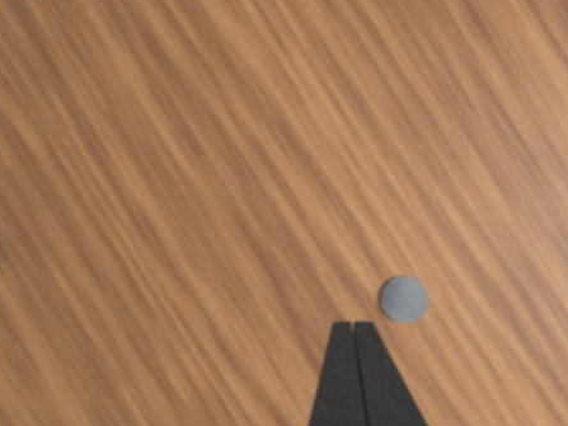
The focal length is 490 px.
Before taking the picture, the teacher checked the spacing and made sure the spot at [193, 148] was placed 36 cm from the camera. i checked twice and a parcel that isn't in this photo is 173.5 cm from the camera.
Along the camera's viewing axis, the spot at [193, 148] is 36 cm out.
